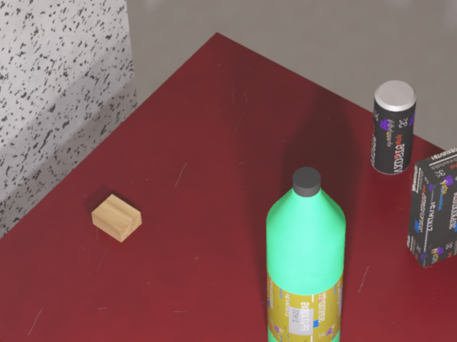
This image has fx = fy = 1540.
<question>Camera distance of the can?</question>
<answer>1.97 m</answer>
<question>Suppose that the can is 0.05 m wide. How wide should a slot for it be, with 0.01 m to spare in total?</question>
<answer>0.06 m</answer>
